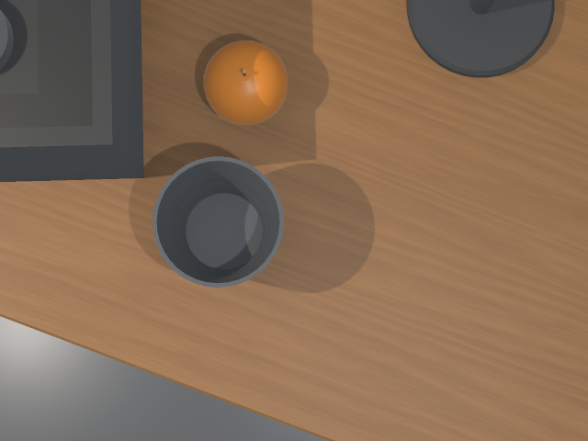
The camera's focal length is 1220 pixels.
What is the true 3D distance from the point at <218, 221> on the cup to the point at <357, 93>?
About 147mm.
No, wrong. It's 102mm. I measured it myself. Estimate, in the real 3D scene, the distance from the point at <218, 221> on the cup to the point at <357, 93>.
102mm.
